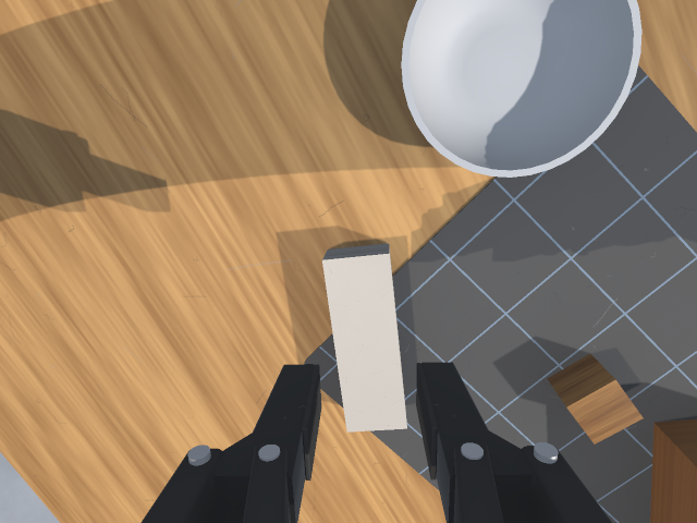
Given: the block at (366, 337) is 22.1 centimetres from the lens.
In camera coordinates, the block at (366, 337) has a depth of 22.1 centimetres.
